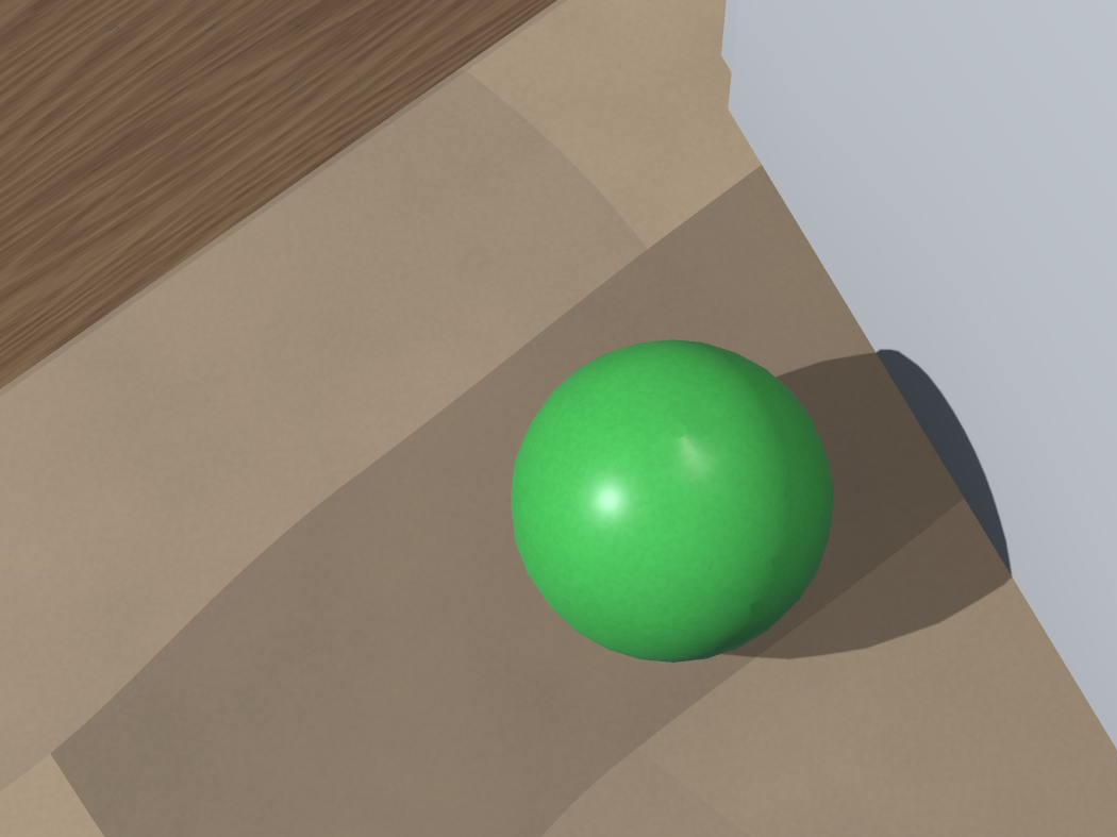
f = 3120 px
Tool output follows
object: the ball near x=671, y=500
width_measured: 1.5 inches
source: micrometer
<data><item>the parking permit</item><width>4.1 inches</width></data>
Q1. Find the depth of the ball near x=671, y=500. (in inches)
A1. 14.1 inches

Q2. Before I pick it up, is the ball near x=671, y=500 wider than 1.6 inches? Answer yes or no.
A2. no

